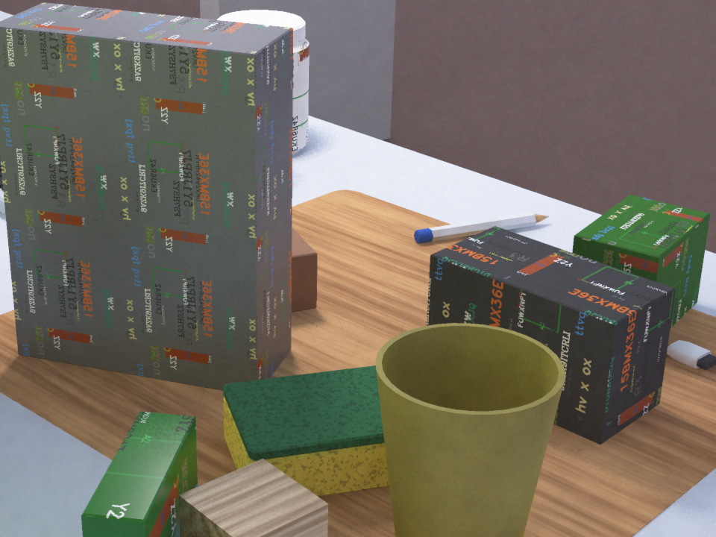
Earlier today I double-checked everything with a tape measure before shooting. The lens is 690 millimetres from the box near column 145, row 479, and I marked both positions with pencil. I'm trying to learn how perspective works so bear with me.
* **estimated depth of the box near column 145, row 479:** 690 millimetres
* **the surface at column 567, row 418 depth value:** 898 millimetres
